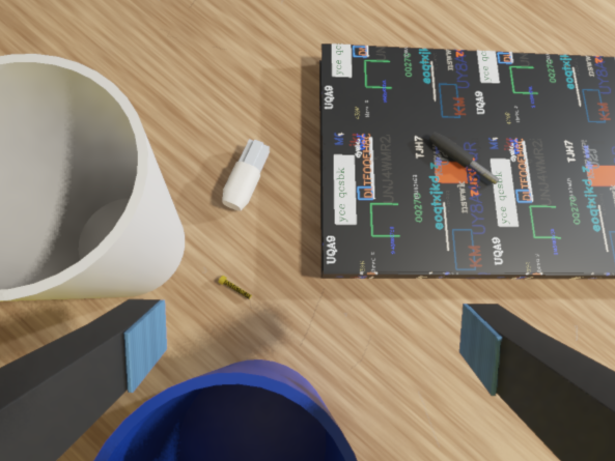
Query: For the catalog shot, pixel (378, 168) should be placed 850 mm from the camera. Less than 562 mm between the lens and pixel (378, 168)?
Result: Yes
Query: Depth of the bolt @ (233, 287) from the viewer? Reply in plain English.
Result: Roughly 220 mm from the viewpoint.
